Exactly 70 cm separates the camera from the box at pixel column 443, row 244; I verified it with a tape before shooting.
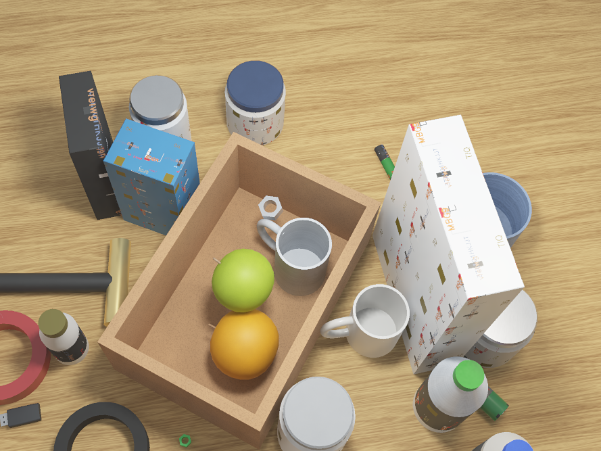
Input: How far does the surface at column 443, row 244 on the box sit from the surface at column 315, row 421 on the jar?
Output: It comes to 21 cm.
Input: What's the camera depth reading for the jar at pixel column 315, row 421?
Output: 76 cm.
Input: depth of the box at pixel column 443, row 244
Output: Depth: 70 cm.
